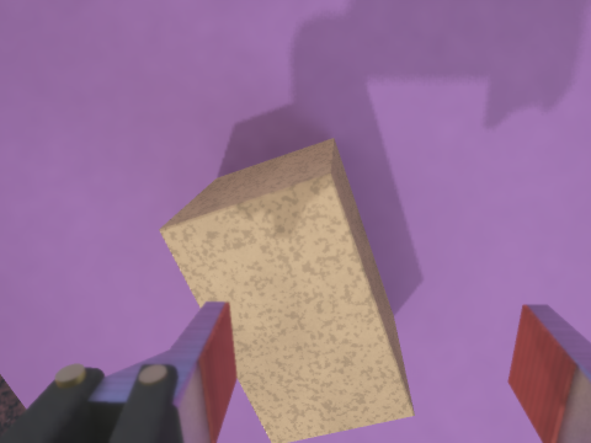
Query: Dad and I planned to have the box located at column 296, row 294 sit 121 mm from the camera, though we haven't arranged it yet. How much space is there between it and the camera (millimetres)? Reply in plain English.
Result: Maybe 154 mm.
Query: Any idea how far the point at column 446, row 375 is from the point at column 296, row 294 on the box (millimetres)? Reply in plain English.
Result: My estimate is 156 mm.
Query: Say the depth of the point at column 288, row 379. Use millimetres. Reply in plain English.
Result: It's roughly 170 mm from the lens.
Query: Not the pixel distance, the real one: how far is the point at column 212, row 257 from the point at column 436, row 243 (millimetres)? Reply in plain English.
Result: Roughly 130 mm in a straight line.
